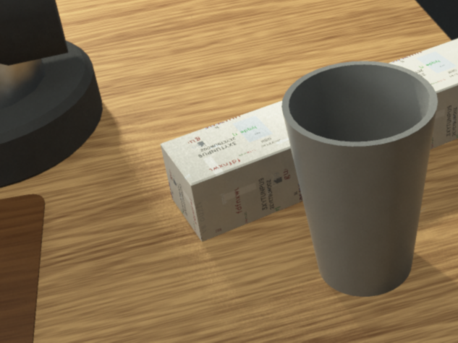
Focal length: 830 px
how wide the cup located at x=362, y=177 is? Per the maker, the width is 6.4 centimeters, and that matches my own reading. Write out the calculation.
Actual size = 6.4 cm, as given
No estimate is needed, so the answer is 6.4 cm.
